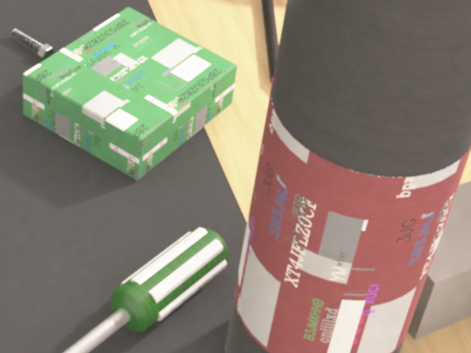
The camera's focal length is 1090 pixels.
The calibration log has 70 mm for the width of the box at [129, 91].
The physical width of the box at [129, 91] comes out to 70 mm.
